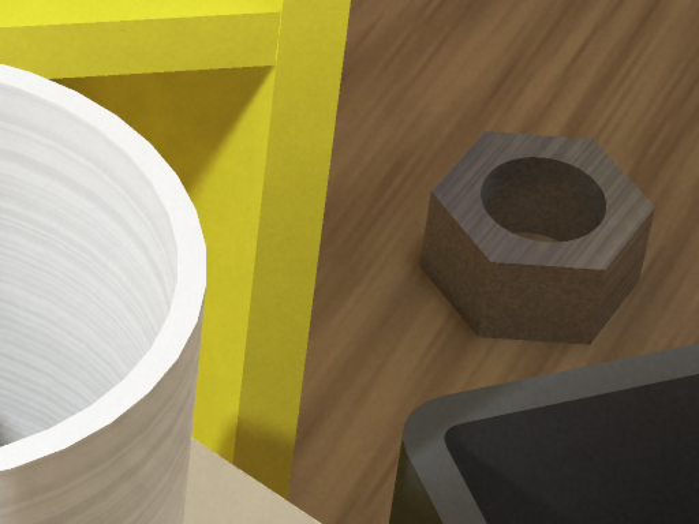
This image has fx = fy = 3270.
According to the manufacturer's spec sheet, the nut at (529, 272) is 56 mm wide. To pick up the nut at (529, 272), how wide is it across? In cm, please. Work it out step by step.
Actual size ≈ 5.6 cm (your figure)
Answer: 5.6 cm
